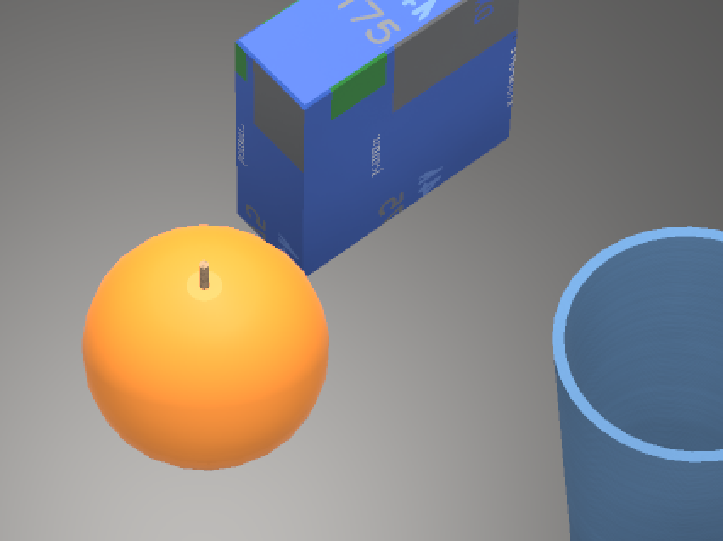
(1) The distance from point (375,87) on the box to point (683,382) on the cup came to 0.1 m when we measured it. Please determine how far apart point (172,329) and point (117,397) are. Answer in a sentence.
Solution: It comes to 0.02 m.
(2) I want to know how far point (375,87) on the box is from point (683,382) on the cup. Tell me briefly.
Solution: 0.1 m, going by the figure you gave.
